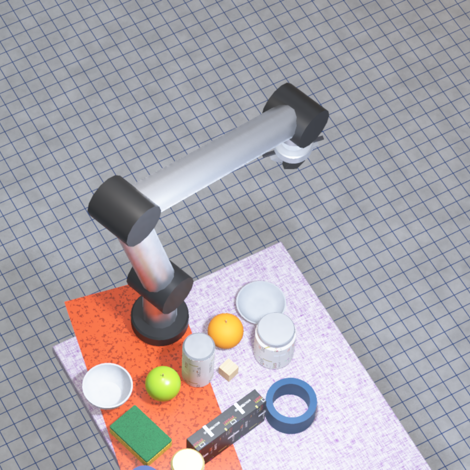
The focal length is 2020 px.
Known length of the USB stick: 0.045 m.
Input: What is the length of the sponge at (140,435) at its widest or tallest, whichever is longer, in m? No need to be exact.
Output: 0.1 m
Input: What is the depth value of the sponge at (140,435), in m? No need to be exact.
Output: 4.1 m
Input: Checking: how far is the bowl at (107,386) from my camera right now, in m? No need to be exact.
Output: 4.1 m
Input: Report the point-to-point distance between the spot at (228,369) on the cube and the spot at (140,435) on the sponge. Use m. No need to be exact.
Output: 0.2 m
